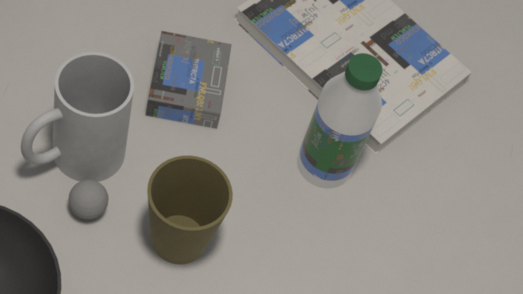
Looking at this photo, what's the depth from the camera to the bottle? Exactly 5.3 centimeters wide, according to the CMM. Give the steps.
Actual size = 5.3 cm (your figure)
Opposite edges: (315, 107), (370, 132)
Size in the image = √((370 − 315)² + (132 − 107)²) = 60 px
Focal length ≈ 1140 px
Depth = focal length × actual size / size in the image = 1140 × 5.3 / 60 = 100.7 cm
